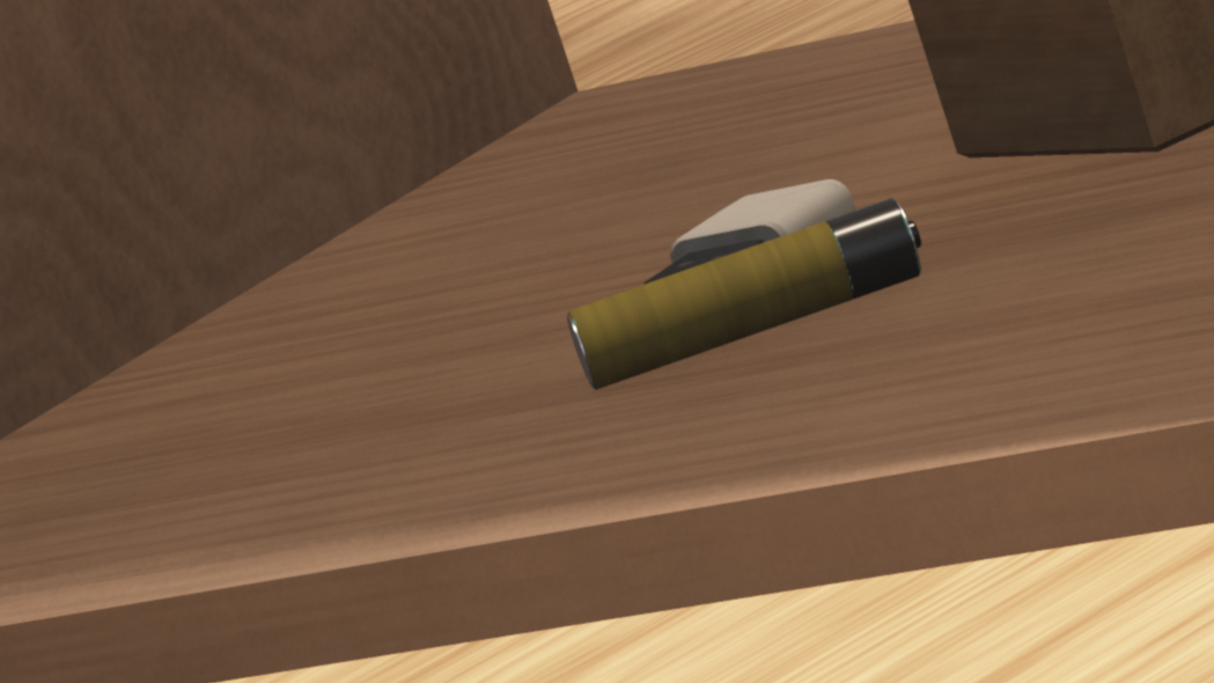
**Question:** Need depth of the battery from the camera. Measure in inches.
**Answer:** Approx. 34.3 inches

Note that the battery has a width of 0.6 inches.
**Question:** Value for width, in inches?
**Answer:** 0.6 inches

